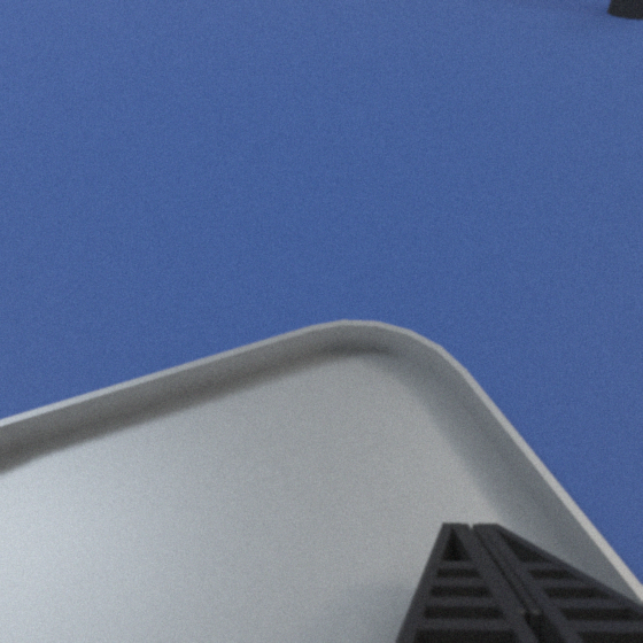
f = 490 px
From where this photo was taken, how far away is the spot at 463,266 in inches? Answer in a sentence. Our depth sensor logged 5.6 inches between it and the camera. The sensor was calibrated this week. Relative to the camera, the spot at 463,266 sits at a depth of 5.6 inches.
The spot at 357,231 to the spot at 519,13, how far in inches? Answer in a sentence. The 3D distance between the spot at 357,231 and the spot at 519,13 comes to 11.5 inches.
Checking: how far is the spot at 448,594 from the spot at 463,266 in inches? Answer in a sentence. As the crow flies, the spot at 448,594 to the spot at 463,266 is 4 inches.
